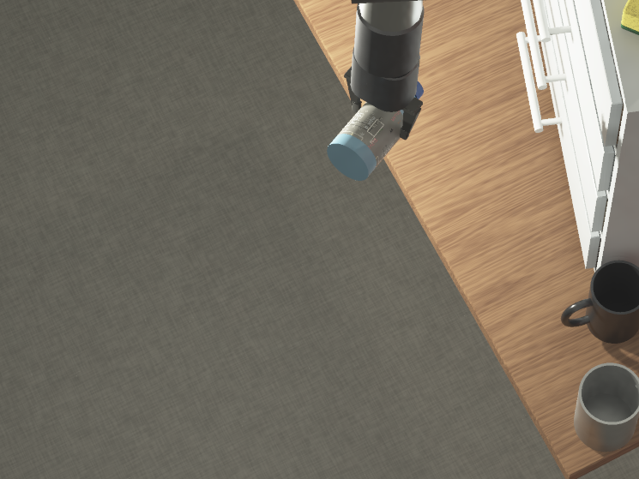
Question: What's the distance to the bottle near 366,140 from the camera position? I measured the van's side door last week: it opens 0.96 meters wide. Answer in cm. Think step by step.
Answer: Real span ≈ 5.1 cm
Edge pixels: (349, 122), (386, 154)
Span in the image = √((386 - 349)² + (154 - 122)²) = 49 px
Focal length ≈ 1790 px
Distance = focal length × real span / span in the image = 1790 × 5.1 / 49 = 186.3 cm
